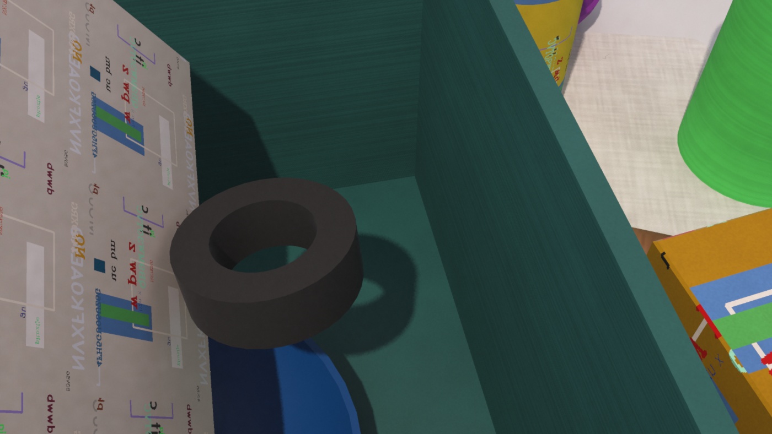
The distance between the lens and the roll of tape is 20.6 cm.
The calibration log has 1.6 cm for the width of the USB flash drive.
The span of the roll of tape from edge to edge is 5.2 cm.
